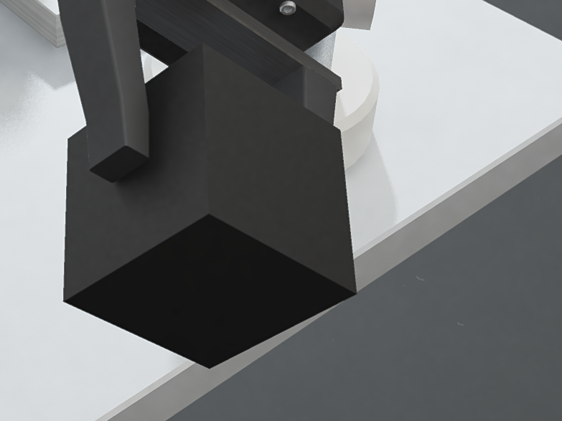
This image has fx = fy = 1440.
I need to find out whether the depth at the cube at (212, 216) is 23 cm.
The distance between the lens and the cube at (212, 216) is 36 cm.
